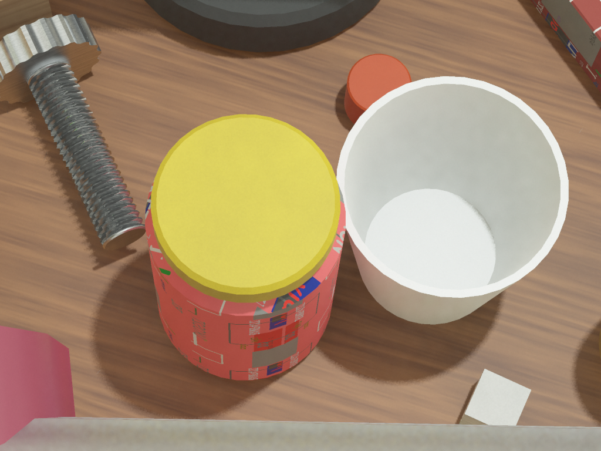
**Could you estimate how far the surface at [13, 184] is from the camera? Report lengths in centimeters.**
About 79.6 centimeters

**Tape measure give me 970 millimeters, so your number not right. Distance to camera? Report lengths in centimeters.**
97 centimeters

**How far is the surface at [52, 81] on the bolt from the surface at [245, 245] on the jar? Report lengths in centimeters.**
About 19.6 centimeters

